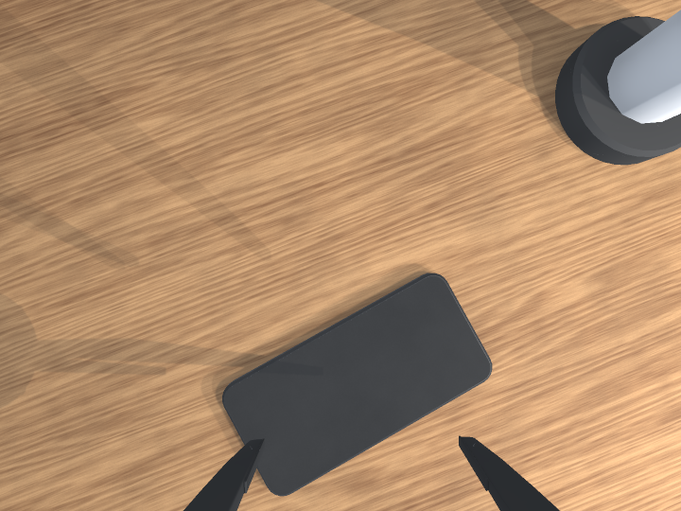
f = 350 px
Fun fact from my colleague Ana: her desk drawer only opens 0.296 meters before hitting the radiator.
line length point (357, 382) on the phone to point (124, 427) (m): 0.148
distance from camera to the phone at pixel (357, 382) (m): 0.218
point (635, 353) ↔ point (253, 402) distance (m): 0.248
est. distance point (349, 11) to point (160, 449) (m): 0.307
